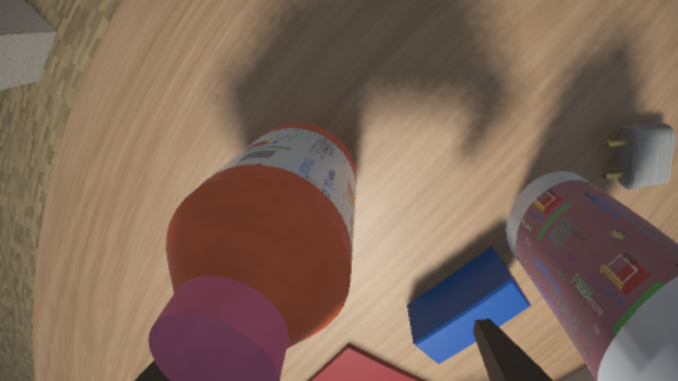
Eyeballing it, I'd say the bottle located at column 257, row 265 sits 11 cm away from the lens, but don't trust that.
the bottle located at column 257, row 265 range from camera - 7.7 cm
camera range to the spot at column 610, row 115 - 15.2 cm
